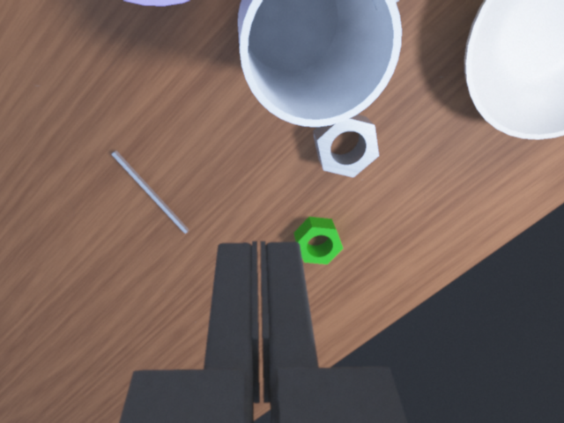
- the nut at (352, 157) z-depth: 0.313 m
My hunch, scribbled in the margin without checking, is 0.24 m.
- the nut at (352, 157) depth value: 0.313 m
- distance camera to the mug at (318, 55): 0.285 m
